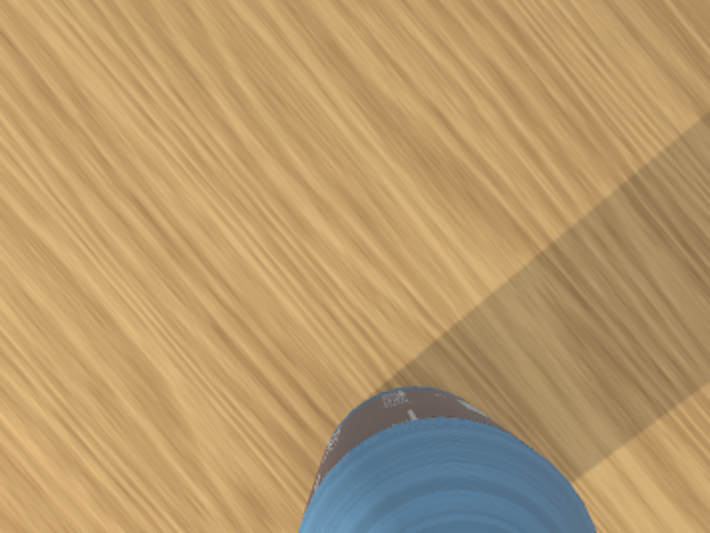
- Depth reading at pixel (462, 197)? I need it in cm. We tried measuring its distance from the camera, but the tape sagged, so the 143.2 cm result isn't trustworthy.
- 31.2 centimetres
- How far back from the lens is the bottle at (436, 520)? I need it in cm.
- 15.8 centimetres
